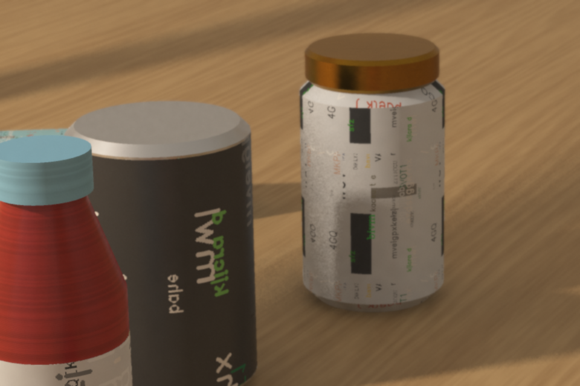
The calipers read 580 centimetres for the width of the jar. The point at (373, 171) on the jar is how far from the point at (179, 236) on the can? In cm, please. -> 13 centimetres
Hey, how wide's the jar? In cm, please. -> I think there's been a mix-up: it looks like 6 centimetres, not 580 centimetres.
